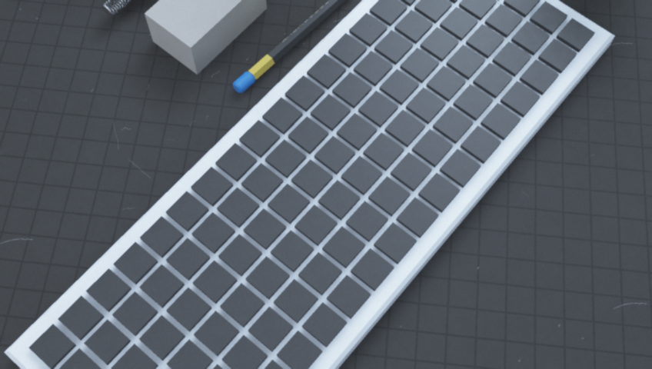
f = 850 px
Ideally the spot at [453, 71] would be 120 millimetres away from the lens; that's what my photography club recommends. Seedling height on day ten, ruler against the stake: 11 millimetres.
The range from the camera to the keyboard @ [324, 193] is 451 millimetres.
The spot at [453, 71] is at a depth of 488 millimetres.
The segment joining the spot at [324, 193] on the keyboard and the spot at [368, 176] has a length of 26 millimetres.
